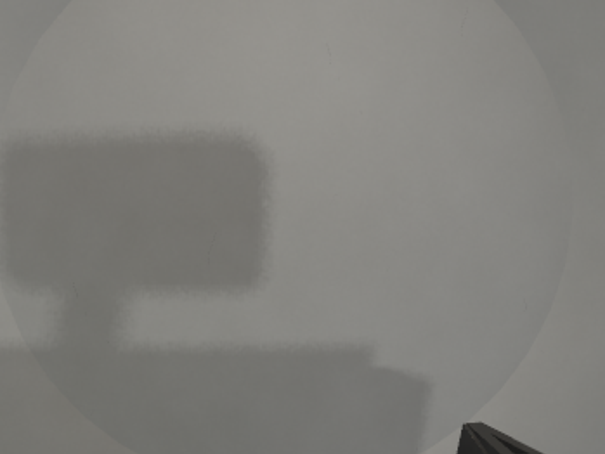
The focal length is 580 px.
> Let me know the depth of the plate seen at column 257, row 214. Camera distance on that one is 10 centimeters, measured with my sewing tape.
10 centimeters.
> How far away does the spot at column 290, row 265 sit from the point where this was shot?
~10.3 centimeters.
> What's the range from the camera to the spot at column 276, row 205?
~10 centimeters.
